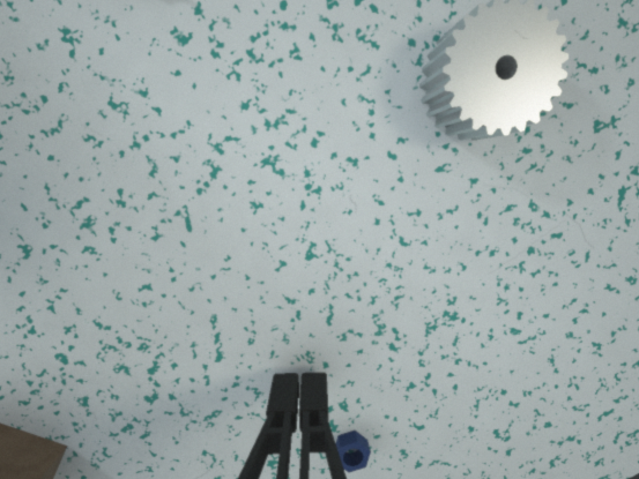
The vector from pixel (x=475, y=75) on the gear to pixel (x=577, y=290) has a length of 96 millimeters.
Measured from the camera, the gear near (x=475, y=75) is 100 millimeters away.
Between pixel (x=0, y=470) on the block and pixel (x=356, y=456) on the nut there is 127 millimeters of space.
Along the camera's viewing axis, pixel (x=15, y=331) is 126 millimeters out.
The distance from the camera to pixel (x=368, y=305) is 133 millimeters.
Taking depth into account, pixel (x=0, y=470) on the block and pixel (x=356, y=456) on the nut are 127 millimeters apart.
